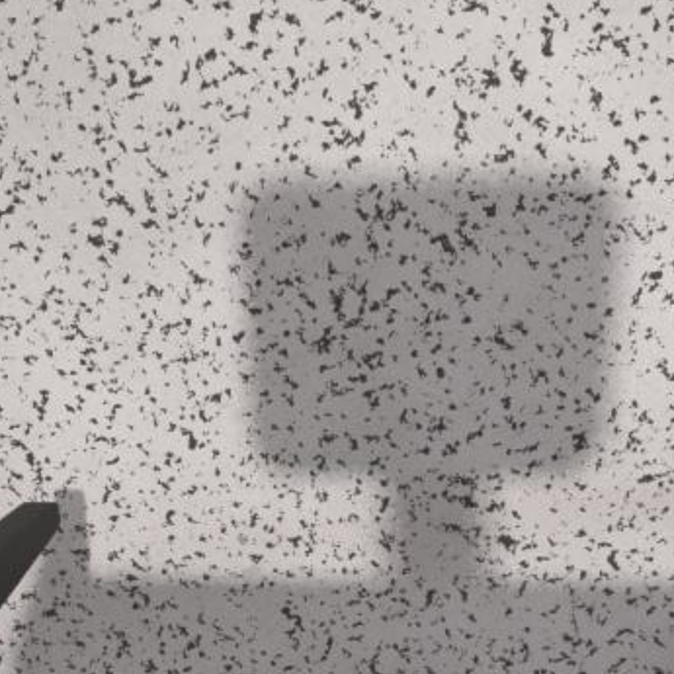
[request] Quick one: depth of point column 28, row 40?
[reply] 111mm
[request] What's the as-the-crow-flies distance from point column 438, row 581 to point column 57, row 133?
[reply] 87mm
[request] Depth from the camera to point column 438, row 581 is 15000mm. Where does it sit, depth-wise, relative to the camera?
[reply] That 15000mm doesn't fit this picture. I'd estimate 121mm.
